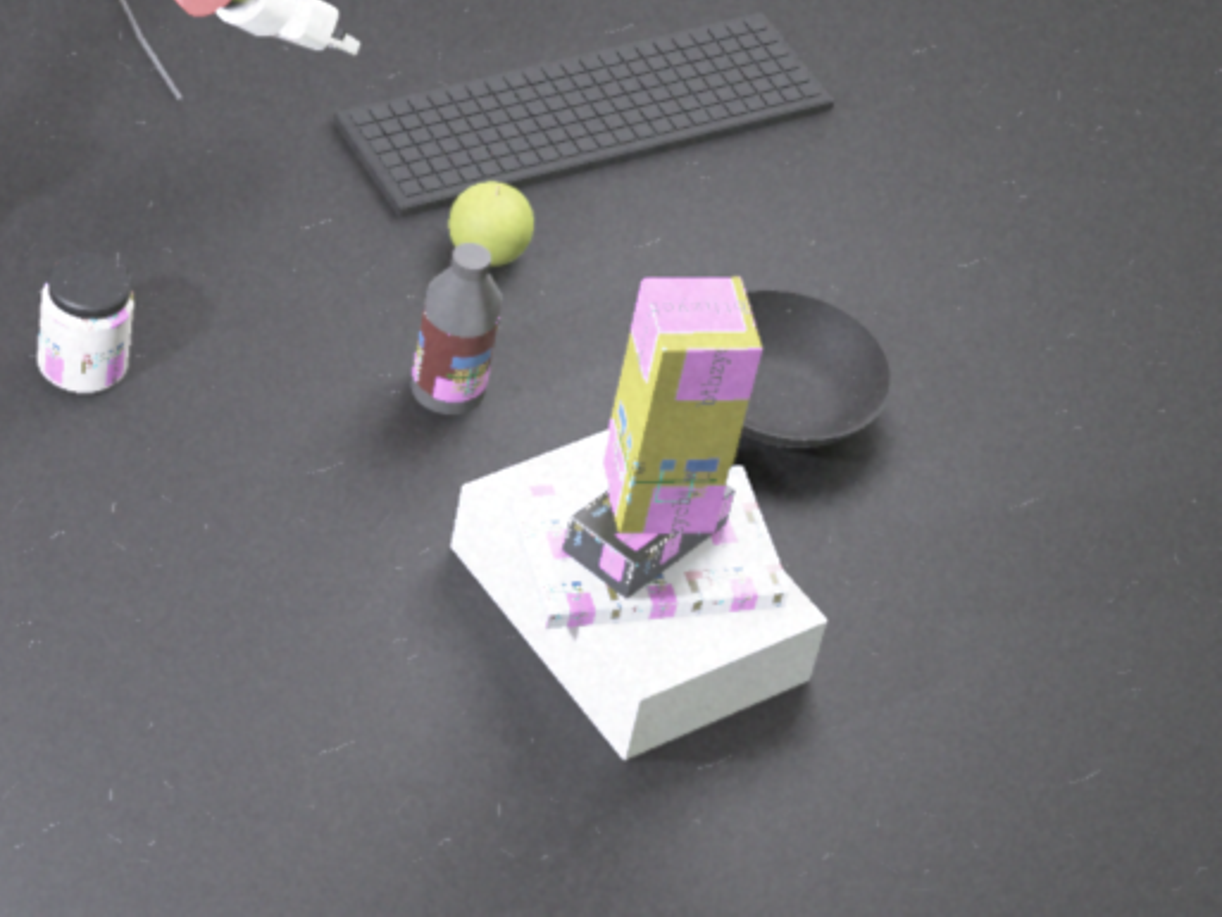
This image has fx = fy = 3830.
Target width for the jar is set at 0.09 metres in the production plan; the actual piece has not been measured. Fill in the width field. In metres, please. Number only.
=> 0.07
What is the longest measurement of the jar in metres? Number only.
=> 0.11
